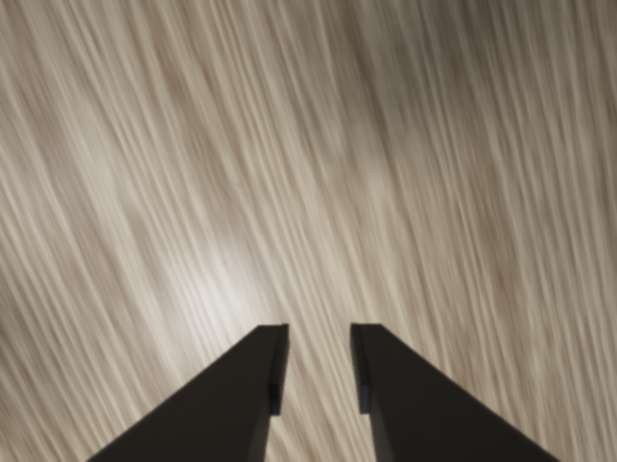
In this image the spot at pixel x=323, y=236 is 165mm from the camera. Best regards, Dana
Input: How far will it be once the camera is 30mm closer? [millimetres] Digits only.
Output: 135
